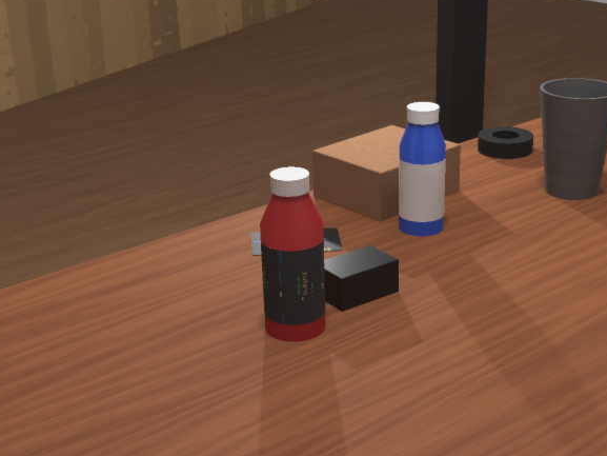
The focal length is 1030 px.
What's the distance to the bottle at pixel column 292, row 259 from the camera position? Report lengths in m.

Its depth is about 0.792 metres.

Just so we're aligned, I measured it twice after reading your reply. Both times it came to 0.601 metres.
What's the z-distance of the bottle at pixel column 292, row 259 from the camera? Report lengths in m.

The answer is 0.601 metres.

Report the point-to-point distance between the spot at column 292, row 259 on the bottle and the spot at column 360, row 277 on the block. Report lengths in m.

It comes to 0.07 metres.

